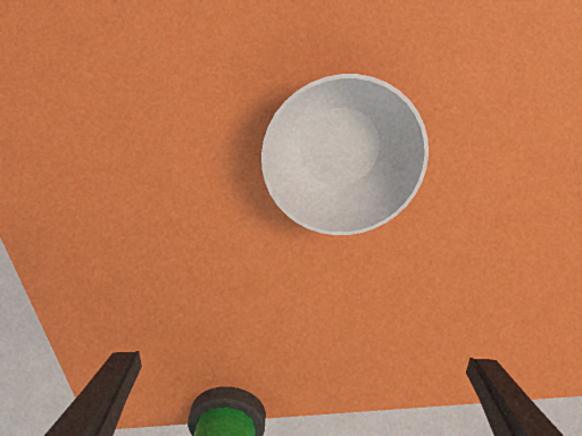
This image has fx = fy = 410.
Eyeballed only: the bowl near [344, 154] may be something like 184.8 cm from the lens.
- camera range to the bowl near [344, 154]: 34.8 cm
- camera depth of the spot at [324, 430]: 160.3 cm
